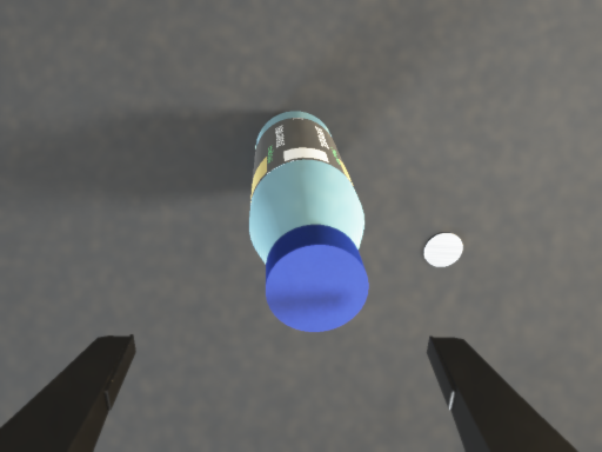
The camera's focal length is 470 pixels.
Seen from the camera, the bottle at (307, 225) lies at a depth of 5.6 in.
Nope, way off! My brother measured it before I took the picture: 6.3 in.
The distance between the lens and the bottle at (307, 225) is 6.3 in.
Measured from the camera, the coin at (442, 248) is 12.9 in away.
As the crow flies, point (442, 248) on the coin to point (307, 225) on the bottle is 7.7 in.
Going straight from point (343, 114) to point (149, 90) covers 4.5 in.
